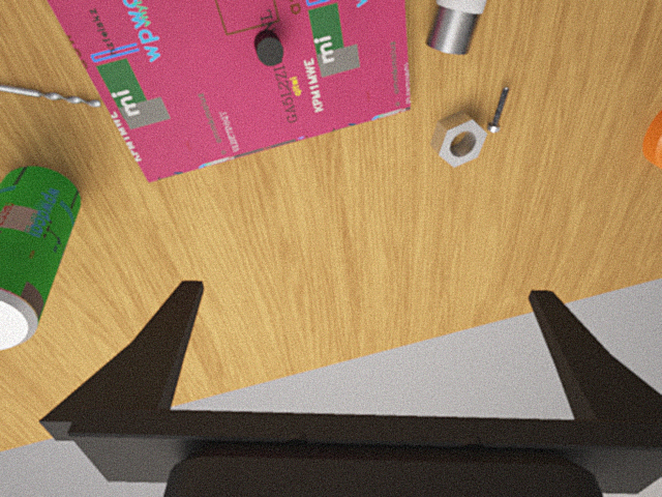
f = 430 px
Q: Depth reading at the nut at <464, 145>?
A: 39 centimeters
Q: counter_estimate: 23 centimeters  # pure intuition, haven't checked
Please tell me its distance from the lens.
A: 39 centimeters
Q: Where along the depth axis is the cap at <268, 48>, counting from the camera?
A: 27 centimeters
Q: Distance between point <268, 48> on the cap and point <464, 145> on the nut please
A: 20 centimeters
